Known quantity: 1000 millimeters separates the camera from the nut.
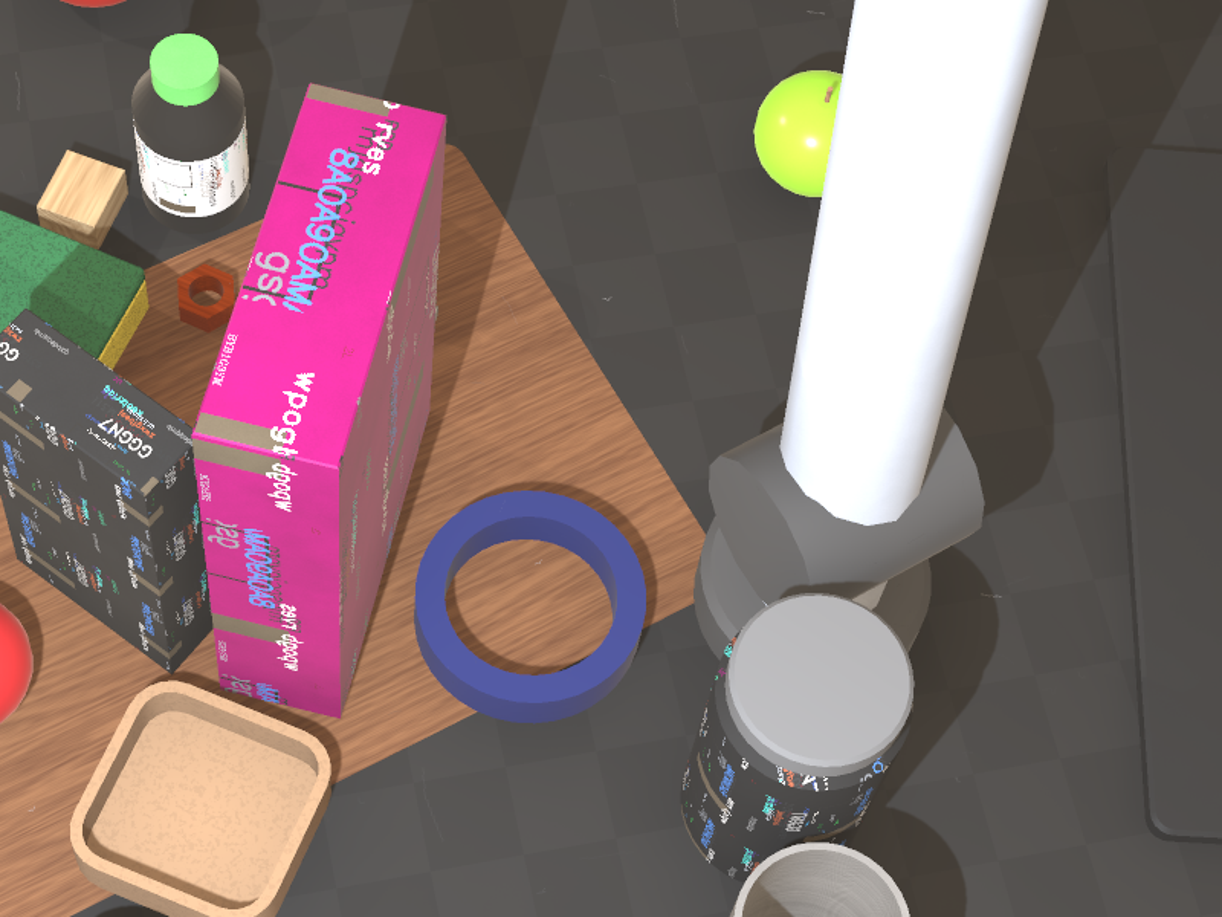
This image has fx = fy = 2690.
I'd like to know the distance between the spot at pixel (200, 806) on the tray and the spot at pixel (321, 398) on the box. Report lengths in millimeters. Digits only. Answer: 205
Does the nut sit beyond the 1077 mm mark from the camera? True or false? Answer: False.
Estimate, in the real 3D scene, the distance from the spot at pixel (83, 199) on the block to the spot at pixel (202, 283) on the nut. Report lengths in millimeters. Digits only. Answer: 54
